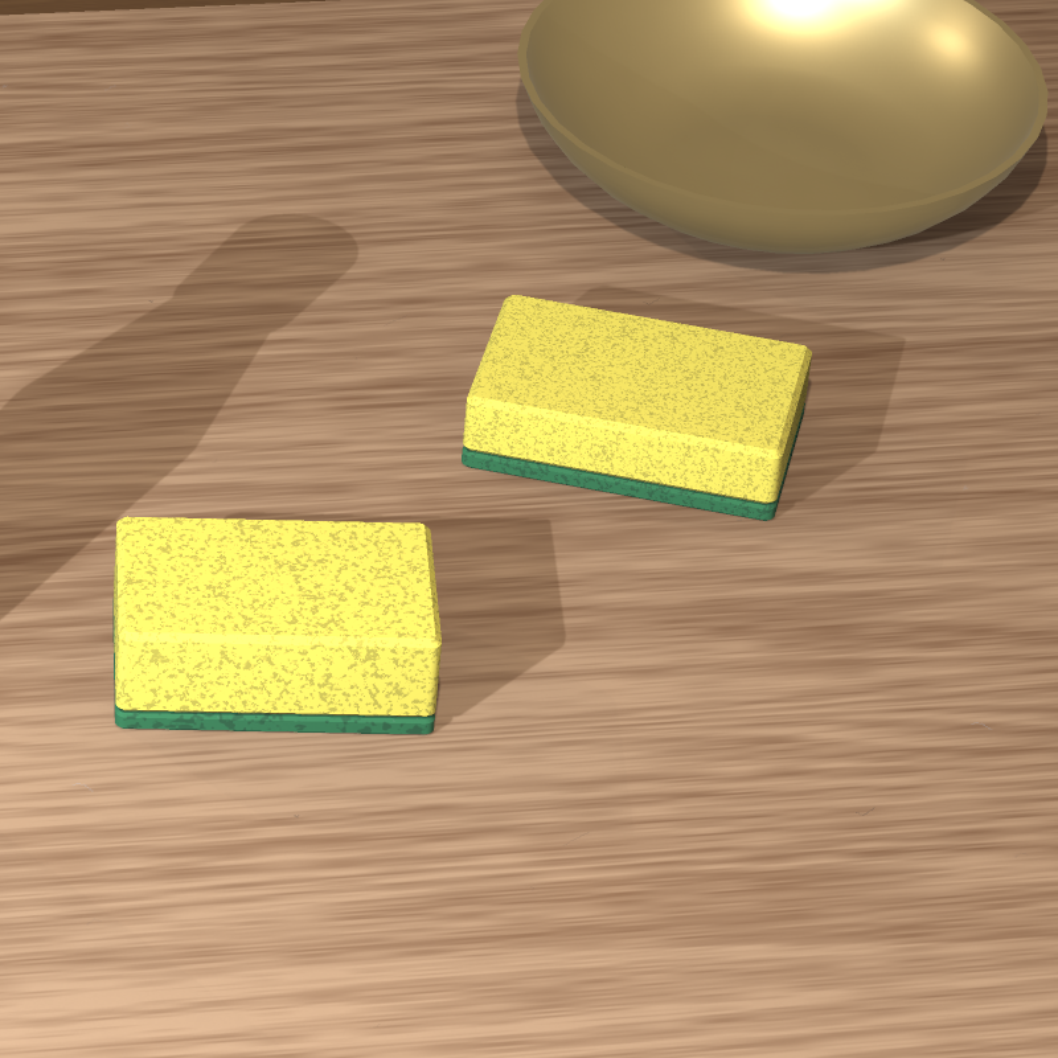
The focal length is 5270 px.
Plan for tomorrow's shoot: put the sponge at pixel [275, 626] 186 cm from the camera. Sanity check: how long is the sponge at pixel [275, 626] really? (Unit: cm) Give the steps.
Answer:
Distance ≈ 155.9 cm
Endpoints: (112, 622), (439, 629)
Size in the image = √((439 - 112)² + (629 - 622)²) = 327 px
Actual size = distance · size in the image / focal length = 155.9 · 327 / 5270 = 9.7 cm
